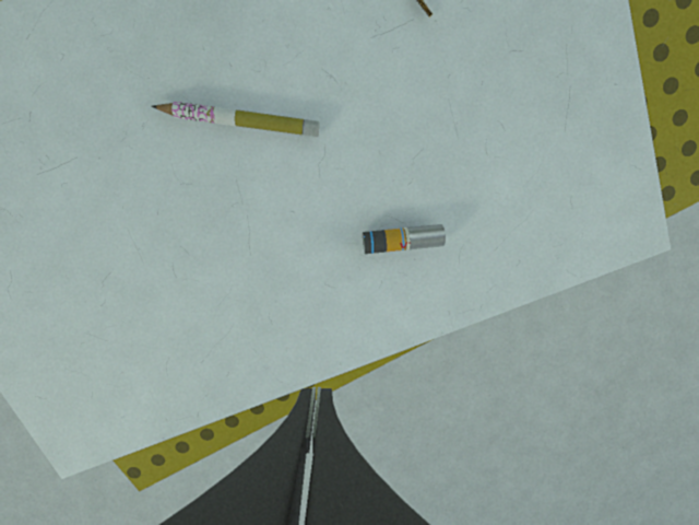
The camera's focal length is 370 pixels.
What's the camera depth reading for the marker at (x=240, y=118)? 10.8 inches.
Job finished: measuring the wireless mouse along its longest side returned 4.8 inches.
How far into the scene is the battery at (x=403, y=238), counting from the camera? 11.6 inches.
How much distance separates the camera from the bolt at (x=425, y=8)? 10.6 inches.
